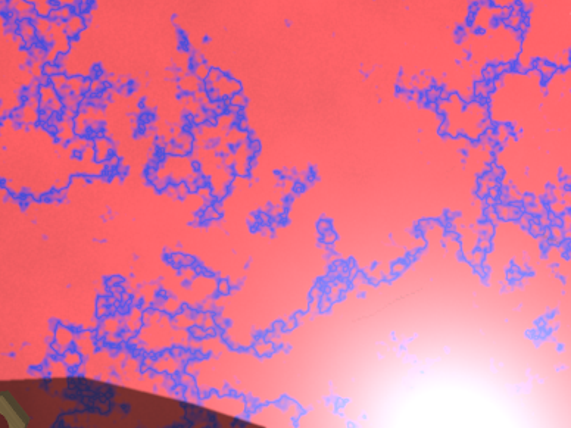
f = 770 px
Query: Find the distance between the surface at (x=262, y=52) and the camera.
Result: The distance between the lens and the surface at (x=262, y=52) is 8.2 in.
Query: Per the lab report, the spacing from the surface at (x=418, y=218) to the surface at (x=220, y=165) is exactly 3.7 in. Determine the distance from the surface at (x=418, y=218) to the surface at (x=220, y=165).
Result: The distance from the surface at (x=418, y=218) to the surface at (x=220, y=165) is 3.7 in.
